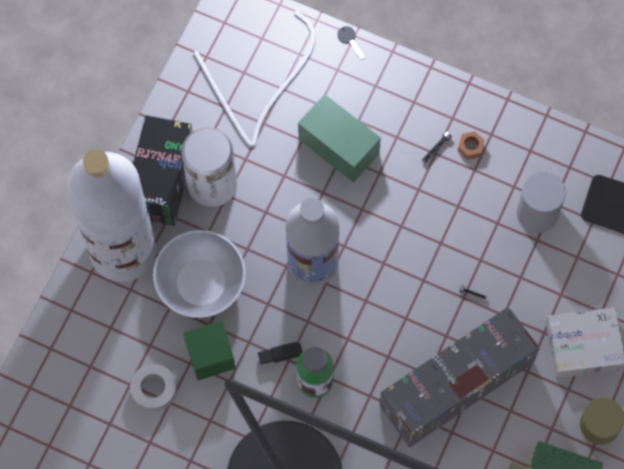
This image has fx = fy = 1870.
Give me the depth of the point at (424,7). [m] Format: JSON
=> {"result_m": 3.55}
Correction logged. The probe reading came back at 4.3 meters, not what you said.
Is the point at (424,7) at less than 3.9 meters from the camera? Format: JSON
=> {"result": false}
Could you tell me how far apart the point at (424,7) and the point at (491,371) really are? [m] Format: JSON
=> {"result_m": 1.64}
